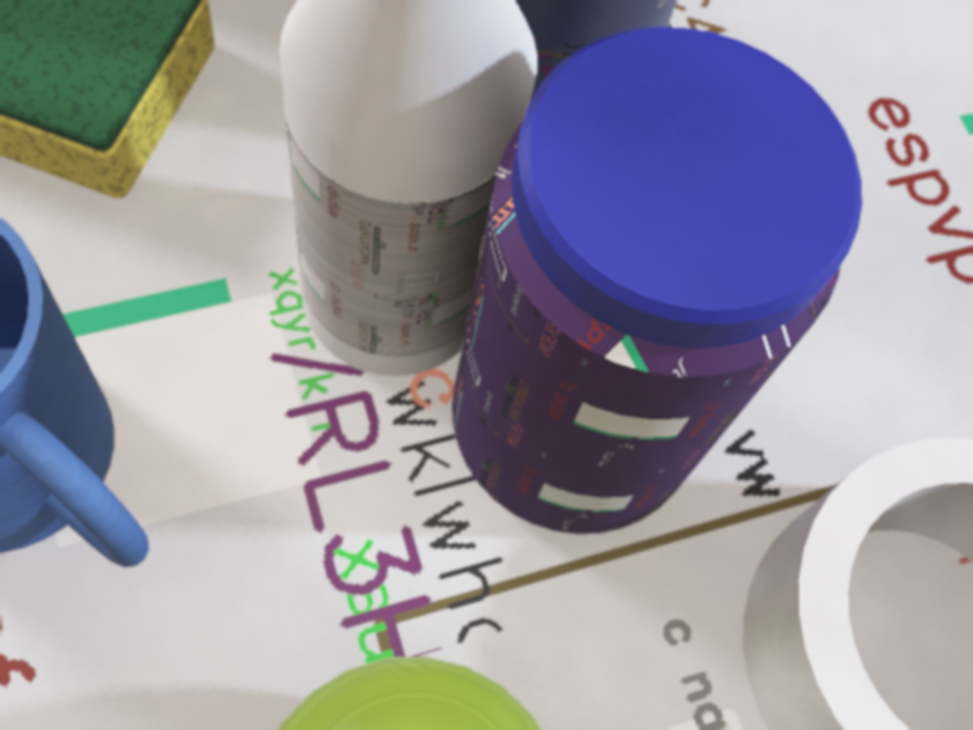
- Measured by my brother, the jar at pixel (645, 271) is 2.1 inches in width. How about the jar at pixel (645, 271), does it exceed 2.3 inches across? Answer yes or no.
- no
